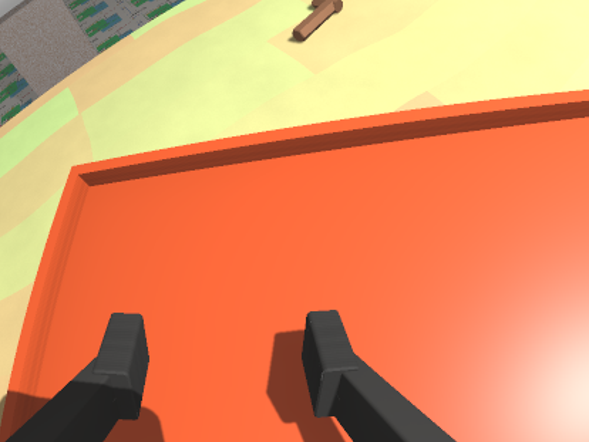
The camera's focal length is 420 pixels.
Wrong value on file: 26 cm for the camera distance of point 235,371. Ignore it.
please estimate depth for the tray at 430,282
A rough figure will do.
The camera is 14 cm from the tray at 430,282.

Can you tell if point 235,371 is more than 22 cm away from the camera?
Nope

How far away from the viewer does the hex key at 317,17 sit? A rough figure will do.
Maybe 23 cm.

